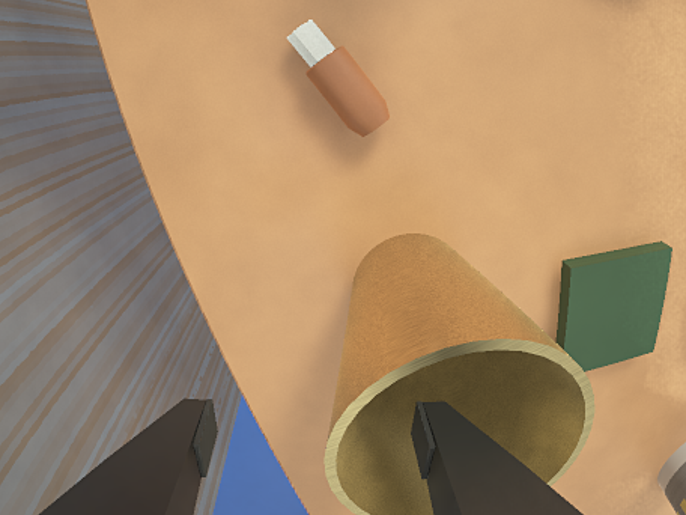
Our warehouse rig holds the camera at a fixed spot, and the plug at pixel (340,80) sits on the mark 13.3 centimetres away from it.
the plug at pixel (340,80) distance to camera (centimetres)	13.3
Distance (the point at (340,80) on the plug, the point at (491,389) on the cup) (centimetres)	11.2
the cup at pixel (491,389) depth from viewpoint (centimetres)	13.8
